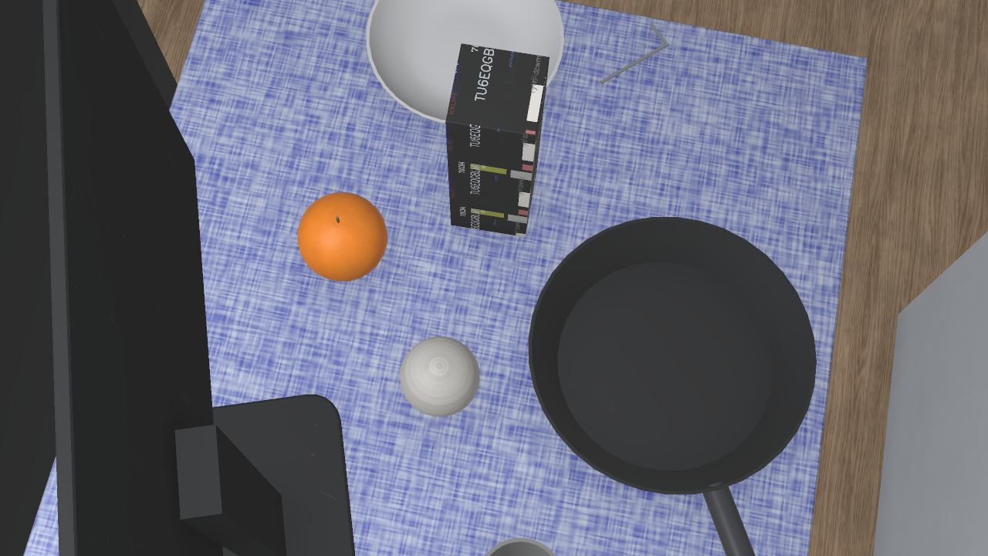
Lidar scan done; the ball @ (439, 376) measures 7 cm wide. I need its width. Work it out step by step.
Actual size = 7.0 cm (from the question)
So the width is 7.0 cm.
